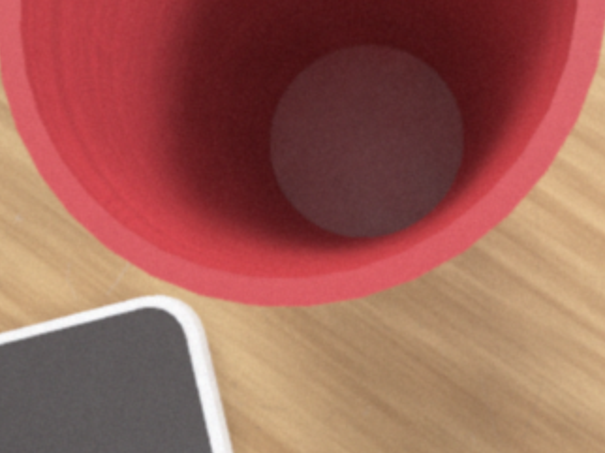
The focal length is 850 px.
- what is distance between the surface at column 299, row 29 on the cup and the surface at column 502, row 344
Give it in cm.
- 7.6 centimetres
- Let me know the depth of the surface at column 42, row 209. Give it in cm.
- 19.5 centimetres
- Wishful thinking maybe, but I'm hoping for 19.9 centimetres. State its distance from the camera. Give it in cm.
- 19.5 centimetres
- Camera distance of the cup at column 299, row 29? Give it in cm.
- 16.7 centimetres
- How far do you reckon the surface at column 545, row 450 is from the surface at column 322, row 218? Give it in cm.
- 6.6 centimetres
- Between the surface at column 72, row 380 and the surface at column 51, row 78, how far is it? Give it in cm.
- 9.7 centimetres
